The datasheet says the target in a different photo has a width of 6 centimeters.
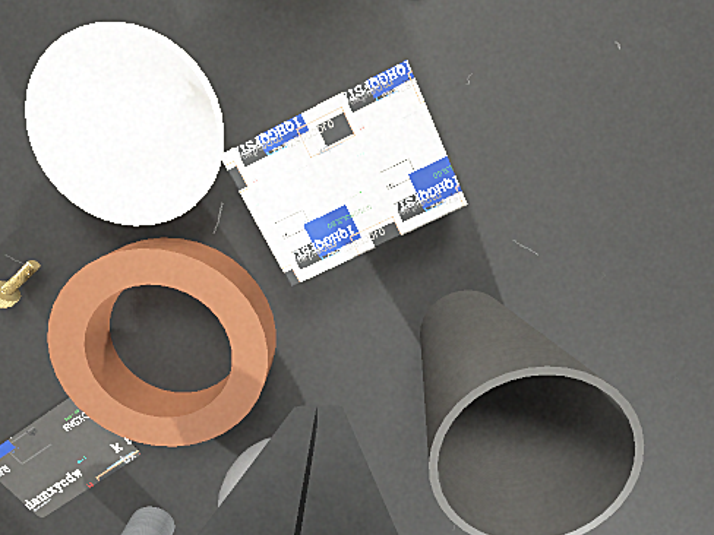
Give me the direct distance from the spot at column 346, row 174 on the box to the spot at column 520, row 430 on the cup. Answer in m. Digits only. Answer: 0.145
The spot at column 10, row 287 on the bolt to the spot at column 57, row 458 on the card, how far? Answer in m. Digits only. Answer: 0.115
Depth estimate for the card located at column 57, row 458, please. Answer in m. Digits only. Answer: 0.279
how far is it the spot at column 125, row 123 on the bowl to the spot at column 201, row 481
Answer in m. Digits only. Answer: 0.217
